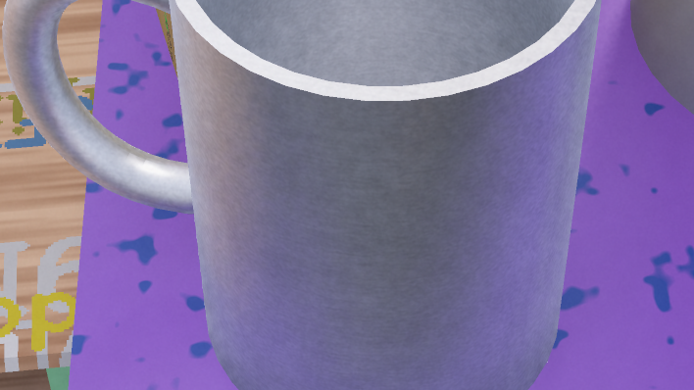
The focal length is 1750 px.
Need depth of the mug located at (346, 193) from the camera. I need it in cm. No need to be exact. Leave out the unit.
27

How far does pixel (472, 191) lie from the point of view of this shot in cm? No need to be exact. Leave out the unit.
27

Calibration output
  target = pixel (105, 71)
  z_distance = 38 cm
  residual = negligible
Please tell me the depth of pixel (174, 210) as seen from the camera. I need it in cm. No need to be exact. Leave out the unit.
33

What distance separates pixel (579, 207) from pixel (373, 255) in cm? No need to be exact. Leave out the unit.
9

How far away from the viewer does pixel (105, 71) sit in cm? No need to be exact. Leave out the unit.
38

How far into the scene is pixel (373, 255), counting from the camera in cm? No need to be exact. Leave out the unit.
27

